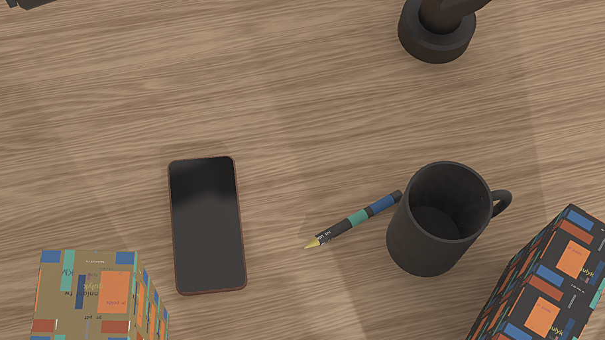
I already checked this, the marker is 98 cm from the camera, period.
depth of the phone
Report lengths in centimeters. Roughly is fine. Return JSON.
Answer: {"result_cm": 97}
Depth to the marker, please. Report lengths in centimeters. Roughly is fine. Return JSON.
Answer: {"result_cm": 98}
